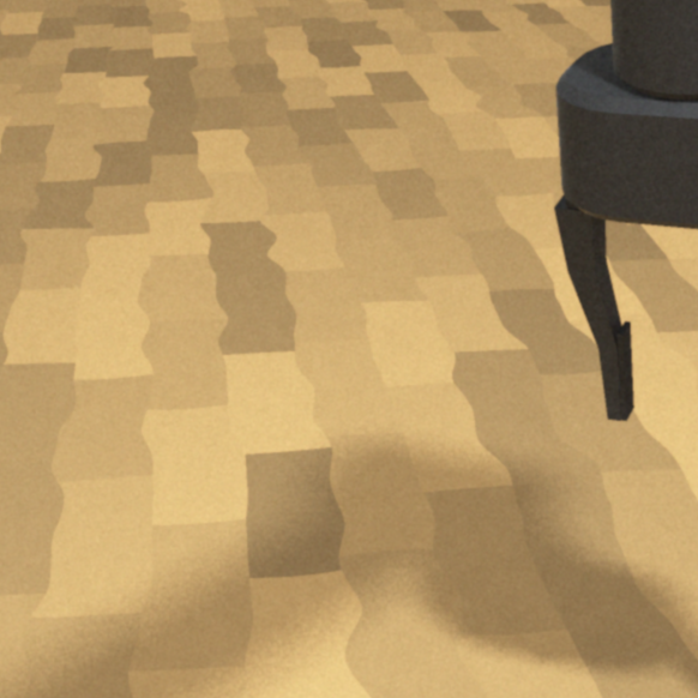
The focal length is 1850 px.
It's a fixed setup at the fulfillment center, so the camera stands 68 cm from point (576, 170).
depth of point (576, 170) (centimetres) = 68
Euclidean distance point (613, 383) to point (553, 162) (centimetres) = 112
